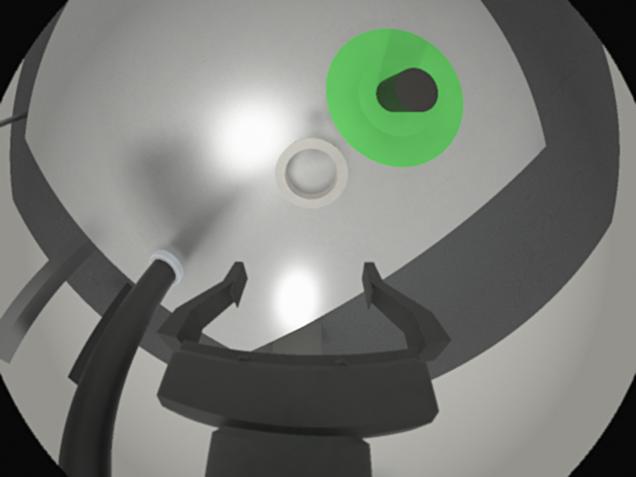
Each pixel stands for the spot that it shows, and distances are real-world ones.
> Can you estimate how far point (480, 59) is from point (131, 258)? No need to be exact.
about 87 centimeters
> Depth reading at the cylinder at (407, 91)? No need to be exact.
about 18 centimeters
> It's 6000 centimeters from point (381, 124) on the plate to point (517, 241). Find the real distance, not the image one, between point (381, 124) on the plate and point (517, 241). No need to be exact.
That 6000 centimeters doesn't fit this picture. I'd estimate 224 centimeters.
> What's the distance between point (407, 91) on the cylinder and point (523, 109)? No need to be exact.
about 33 centimeters
